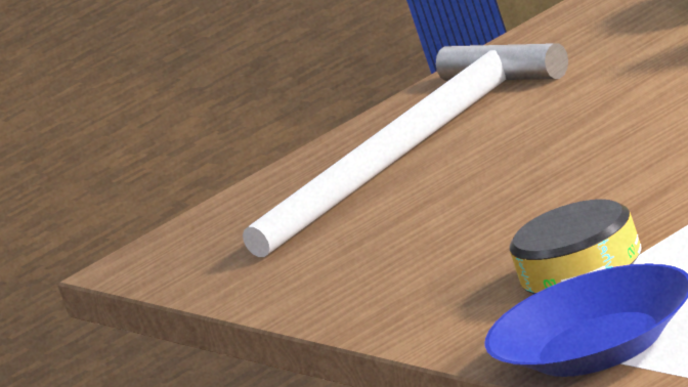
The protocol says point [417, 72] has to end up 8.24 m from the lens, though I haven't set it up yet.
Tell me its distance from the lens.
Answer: 6.8 m.
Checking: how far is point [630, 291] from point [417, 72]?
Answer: 3.37 m.
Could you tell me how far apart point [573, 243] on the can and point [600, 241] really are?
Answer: 0.02 m.
